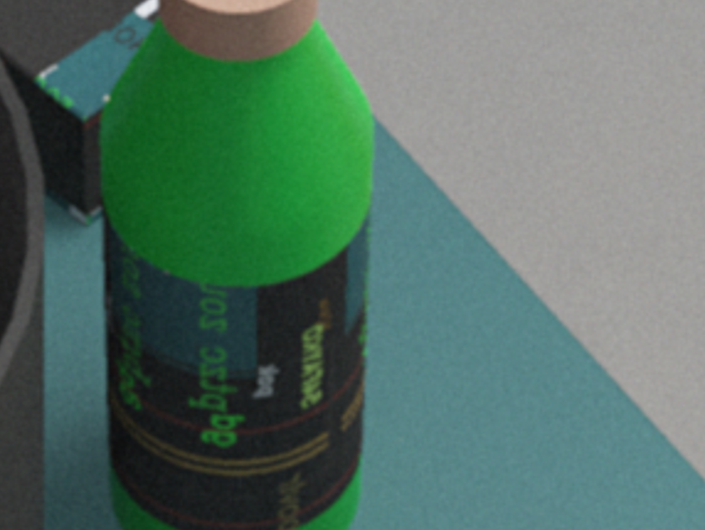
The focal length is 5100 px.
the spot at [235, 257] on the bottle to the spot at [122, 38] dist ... 138 mm
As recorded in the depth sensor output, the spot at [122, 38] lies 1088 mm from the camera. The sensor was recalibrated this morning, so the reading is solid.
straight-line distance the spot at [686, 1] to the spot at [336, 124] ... 1460 mm
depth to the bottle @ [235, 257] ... 961 mm
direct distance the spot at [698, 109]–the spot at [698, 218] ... 66 mm
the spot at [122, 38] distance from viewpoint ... 1088 mm
